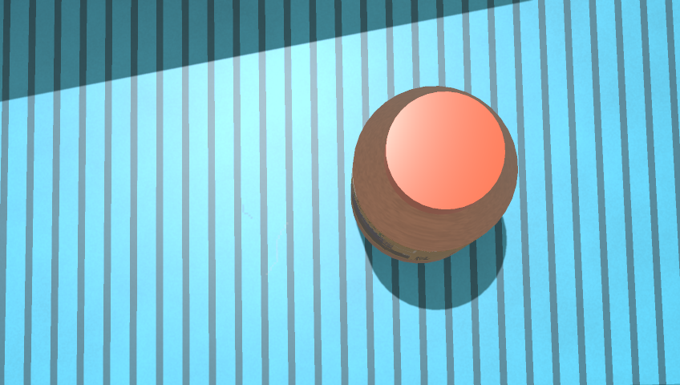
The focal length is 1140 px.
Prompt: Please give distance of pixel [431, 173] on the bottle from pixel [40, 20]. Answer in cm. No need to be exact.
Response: About 17 centimetres.

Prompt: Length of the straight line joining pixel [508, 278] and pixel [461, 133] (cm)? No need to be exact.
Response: It's about 11 centimetres.

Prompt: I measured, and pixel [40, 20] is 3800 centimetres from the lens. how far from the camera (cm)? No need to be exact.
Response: Roughly 39 centimetres. The 3800 centimetres figure must have the wrong number or unit.

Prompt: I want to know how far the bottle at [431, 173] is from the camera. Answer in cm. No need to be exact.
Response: About 29 centimetres from the camera.

